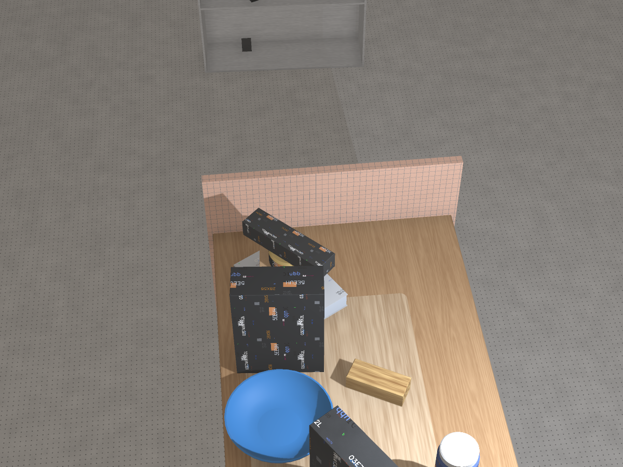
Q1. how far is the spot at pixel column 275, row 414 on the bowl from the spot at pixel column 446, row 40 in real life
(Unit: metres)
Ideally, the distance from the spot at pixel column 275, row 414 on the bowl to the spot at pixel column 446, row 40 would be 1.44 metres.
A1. 2.28 metres

